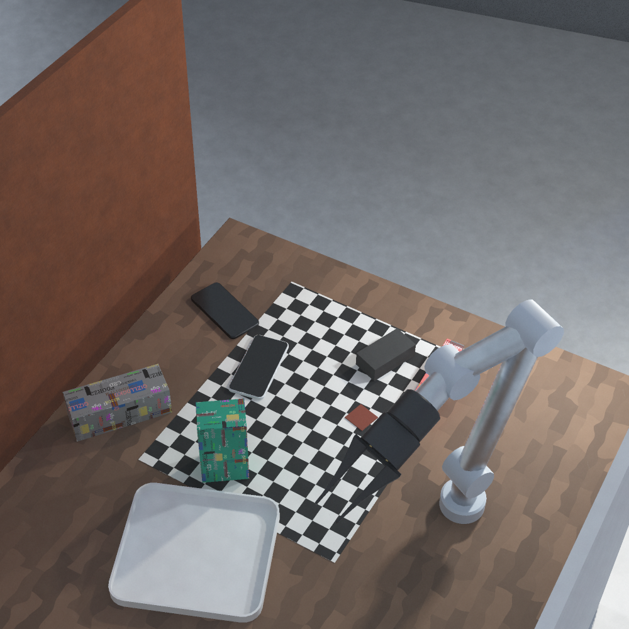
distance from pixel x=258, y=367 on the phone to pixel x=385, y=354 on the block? Somewhere around 0.8 feet.
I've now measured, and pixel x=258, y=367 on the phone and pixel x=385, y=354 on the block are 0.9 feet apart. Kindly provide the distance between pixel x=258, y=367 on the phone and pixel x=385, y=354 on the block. 0.9 feet
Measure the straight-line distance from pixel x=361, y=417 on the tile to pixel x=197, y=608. It comes to 1.8 feet.
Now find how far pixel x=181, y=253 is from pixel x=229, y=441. It comes to 2.7 feet.
